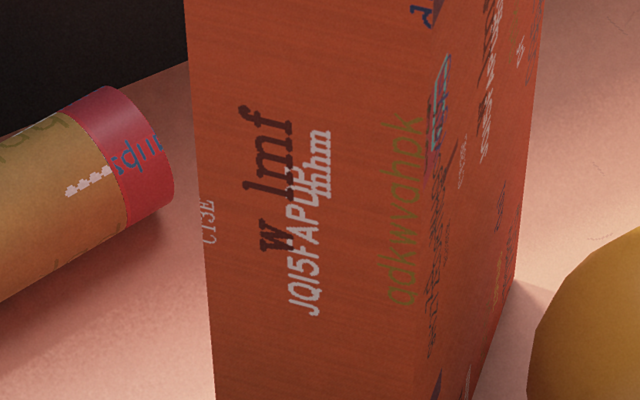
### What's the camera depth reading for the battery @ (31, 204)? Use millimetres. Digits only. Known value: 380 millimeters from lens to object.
380

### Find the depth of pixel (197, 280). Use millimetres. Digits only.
398

